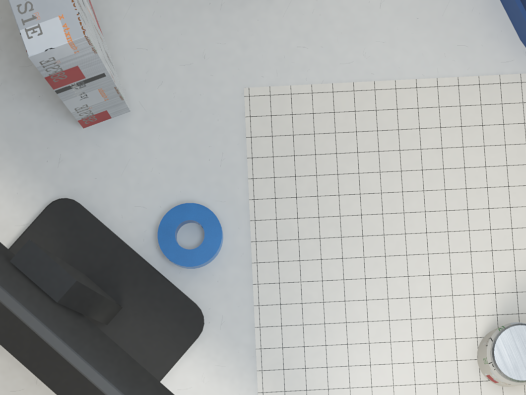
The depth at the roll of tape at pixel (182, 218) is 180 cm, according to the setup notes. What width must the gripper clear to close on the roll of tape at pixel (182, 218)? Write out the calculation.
Distance = 180.0 cm, as given
Edge pixels: (162, 251), (217, 220)
Size in the image = √((217 − 162)² + (251 − 220)²) = 63 px
Focal length ≈ 1210 px
Actual size = distance × size in the image / focal length = 180.0 × 63 / 1210 = 9.4 cm
